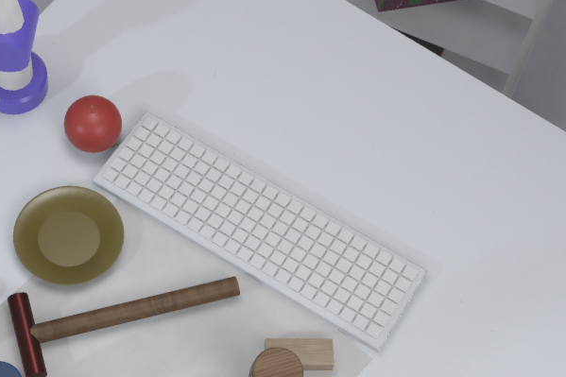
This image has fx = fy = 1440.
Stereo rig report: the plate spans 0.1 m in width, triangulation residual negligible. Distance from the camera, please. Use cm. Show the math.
True size = 10.0 cm, as given
Edge pixels: (13, 235), (124, 235)
Size in the image = 124 - 13 = 111 px
Distance = focal length * true size / size in the image = 1440 * 10.0 / 111 = 129.7 cm
